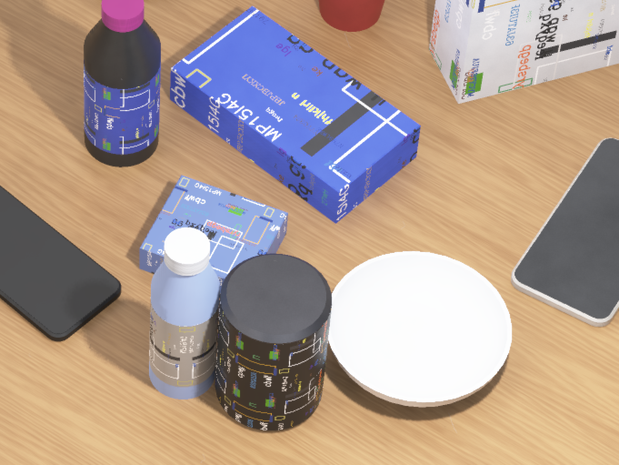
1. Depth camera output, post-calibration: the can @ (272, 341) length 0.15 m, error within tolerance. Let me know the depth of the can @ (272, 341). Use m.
2.16 m
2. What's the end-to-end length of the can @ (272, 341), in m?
0.15 m
